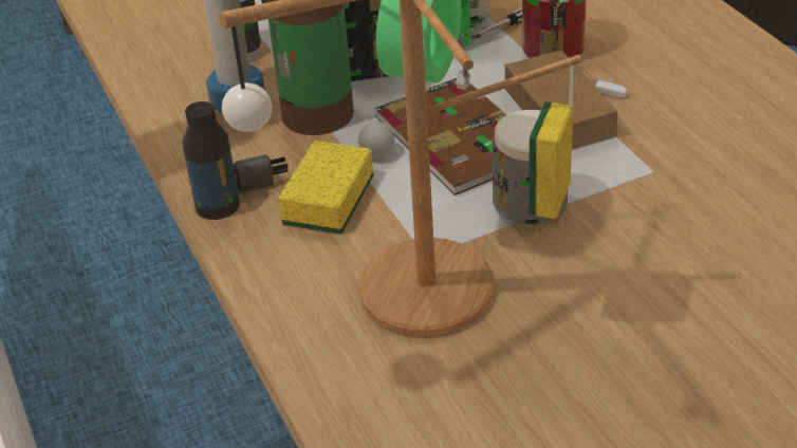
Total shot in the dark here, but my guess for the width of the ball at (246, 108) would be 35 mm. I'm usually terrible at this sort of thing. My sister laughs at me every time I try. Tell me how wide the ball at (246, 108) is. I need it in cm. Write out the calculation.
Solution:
Depth ≈ 98.4 cm
Edges: (222, 107), (271, 107)
Size in pixels = 271 - 222 = 49 px
Focal length ≈ 1220 px
Real size = depth × size in pixels / focal length = 98.4 × 49 / 1220 = 4.0 cm
